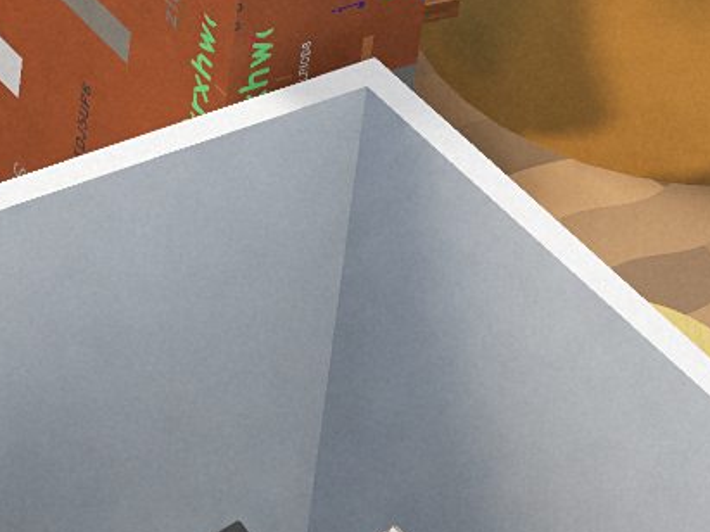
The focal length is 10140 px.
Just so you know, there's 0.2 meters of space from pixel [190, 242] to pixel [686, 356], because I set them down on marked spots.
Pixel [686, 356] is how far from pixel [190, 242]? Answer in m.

0.2 metres.

